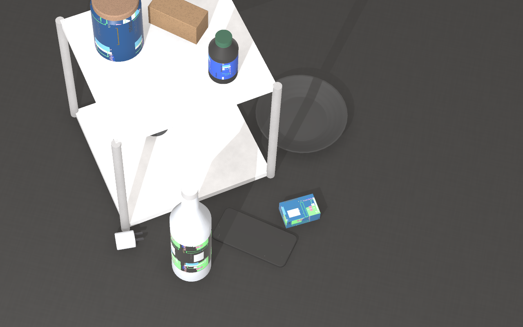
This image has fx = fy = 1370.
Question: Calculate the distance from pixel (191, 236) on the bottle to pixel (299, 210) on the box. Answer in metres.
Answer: 0.3 metres

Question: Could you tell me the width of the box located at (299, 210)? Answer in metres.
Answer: 0.05 metres

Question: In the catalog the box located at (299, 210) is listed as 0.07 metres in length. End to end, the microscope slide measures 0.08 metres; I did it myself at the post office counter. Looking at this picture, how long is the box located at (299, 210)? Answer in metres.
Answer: 0.07 metres

